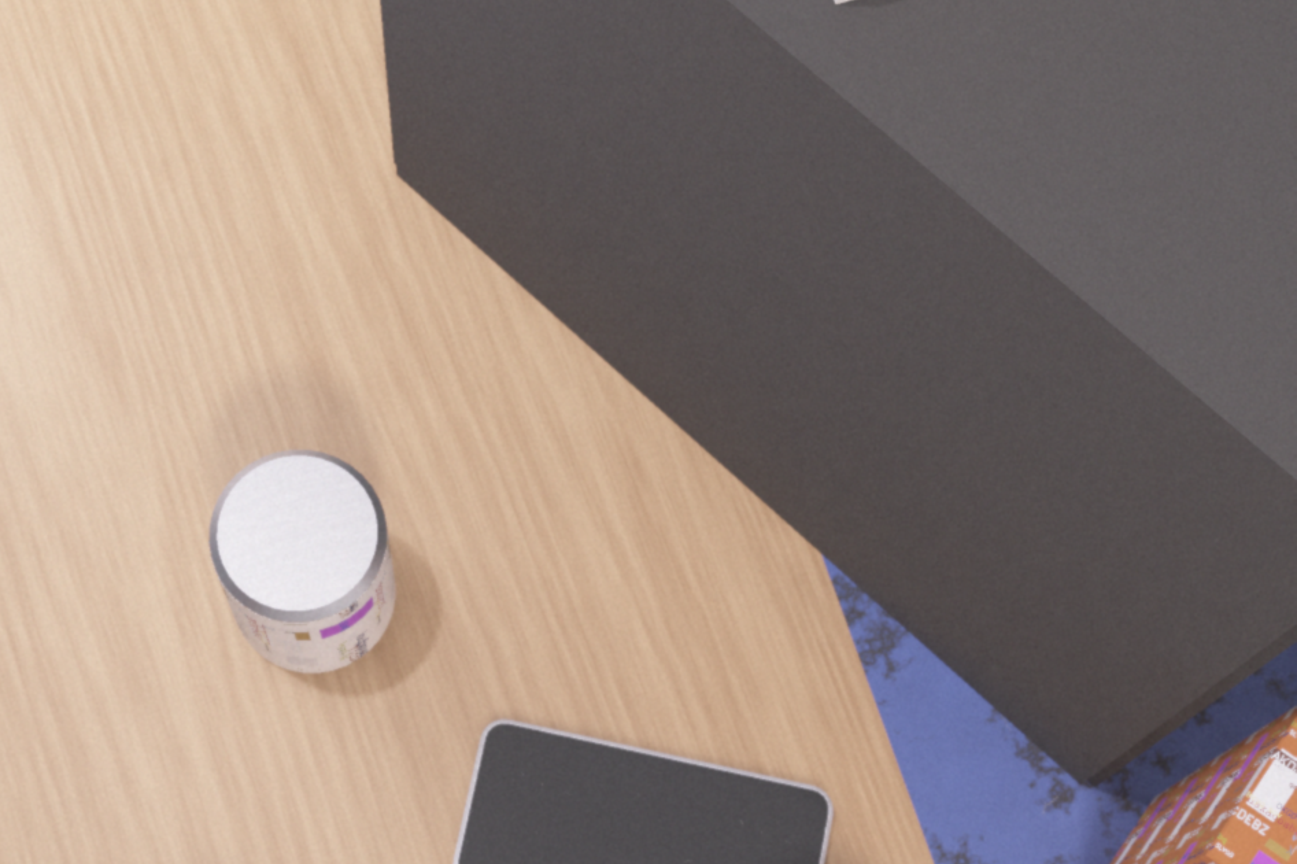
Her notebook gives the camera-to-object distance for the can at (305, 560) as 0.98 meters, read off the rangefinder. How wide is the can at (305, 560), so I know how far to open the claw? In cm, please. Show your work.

Depth = 98.0 cm (your figure)
Edges: (222, 588), (387, 533)
Apparent span = √((387 - 222)² + (588 - 533)²) = 174 px
Focal length ≈ 2620 px
Physical span = depth × apparent span / focal length = 98.0 × 174 / 2620 = 6.5 cm
